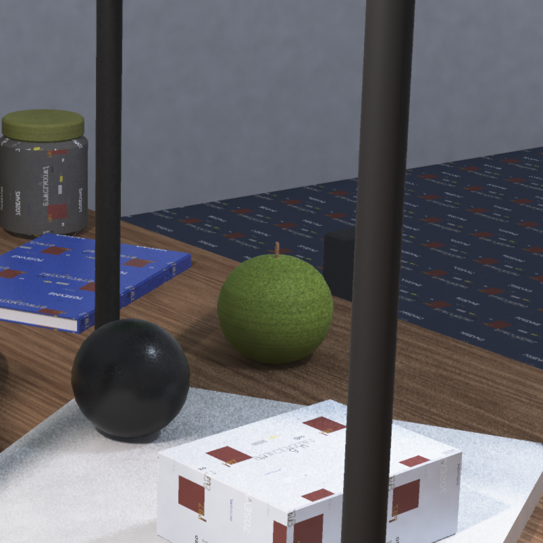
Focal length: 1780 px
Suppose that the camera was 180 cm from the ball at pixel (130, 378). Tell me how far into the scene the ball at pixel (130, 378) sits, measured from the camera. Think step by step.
Distance from the camera ≈ 180.0 cm (from the question)
There's nothing to calculate: the depth is 180.0 cm.
